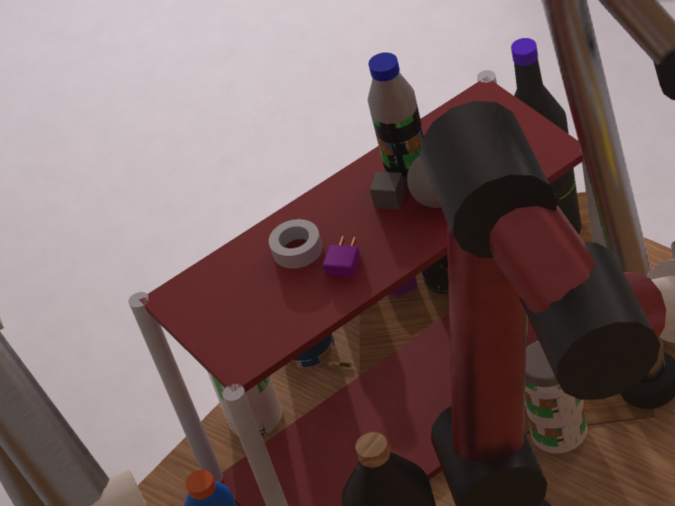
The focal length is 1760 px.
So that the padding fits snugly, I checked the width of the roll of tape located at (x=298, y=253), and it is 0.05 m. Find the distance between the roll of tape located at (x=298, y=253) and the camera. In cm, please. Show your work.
Real size = 5.0 cm (from the question)
Endpoints: (271, 251), (319, 235)
Apparent size = sqrt((319 - 271)**2 + (251 - 235)**2) = 51 px
Depth = focal length * real size / apparent size = 1760 * 5.0 / 51 = 172.5 cm
